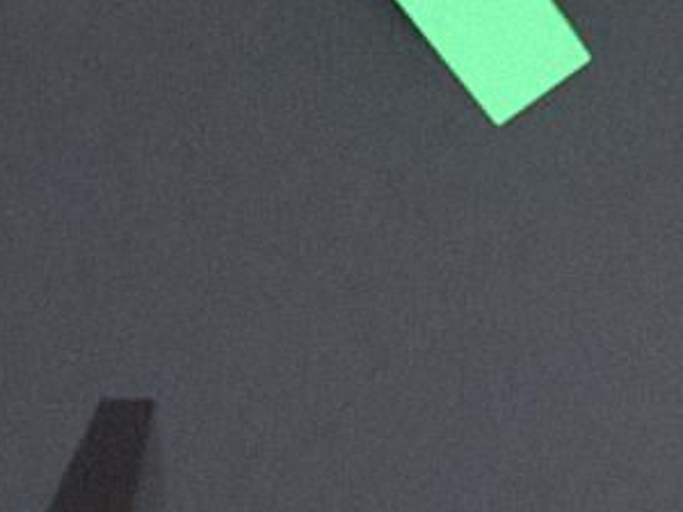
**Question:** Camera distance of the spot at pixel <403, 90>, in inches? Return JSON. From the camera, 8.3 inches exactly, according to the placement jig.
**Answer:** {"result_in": 8.3}

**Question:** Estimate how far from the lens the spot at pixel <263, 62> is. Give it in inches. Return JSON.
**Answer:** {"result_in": 8.2}

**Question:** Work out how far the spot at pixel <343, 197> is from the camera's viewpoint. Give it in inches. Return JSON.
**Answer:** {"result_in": 8.7}

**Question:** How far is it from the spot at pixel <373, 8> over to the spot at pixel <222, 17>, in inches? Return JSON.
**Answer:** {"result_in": 1.1}

